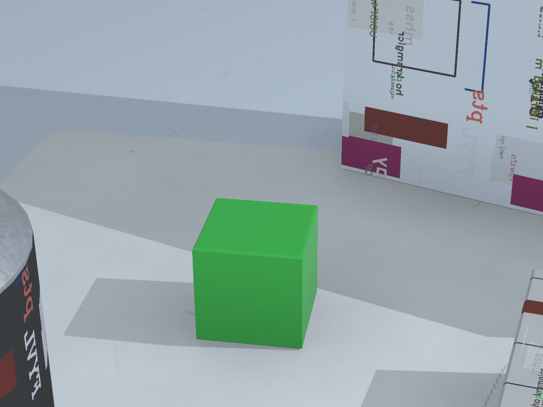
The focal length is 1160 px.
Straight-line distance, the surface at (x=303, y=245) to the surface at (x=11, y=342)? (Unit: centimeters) 16 centimetres
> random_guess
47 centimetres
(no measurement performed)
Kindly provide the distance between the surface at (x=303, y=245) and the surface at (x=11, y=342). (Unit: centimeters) 16 centimetres
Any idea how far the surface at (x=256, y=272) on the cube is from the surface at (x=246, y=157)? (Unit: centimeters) 15 centimetres
